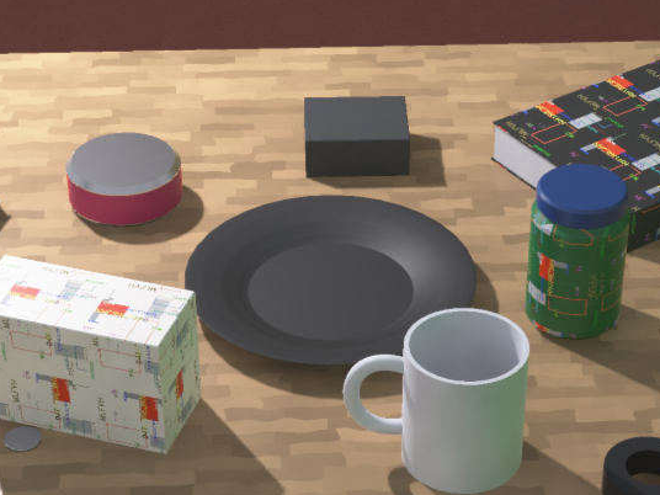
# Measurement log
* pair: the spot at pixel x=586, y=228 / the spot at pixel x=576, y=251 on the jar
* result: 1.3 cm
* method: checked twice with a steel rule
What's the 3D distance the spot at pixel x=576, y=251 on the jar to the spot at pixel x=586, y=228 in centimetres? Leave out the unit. 1.3
